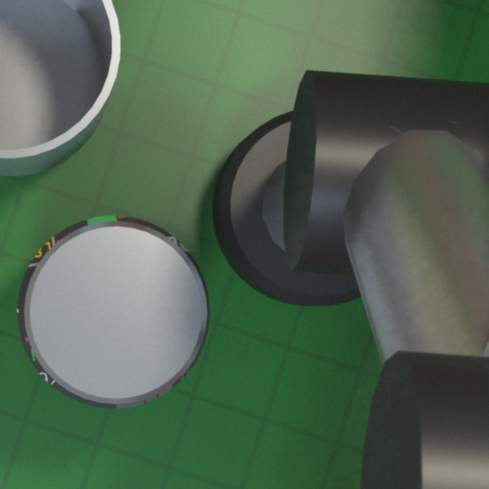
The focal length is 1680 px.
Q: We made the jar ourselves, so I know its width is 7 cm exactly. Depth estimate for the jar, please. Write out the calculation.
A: True size ≈ 7.0 cm (as stated)
Opposite edges: (17, 311), (209, 311)
Apparent size = 209 - 17 = 192 px
Distance = focal length * true size / apparent size = 1680 * 7.0 / 192 = 61.2 cm
